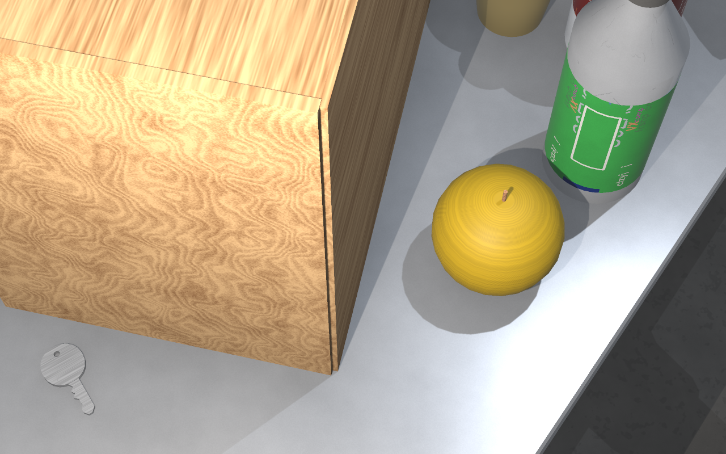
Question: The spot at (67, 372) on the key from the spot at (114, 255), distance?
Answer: 12.4 cm

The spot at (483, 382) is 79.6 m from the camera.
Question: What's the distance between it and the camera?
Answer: It looks closer to 79.6 cm, so I'd double-check that 79.6 m.

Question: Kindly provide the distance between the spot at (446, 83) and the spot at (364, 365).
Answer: 22.3 cm

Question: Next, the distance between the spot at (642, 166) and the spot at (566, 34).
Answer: 13 cm

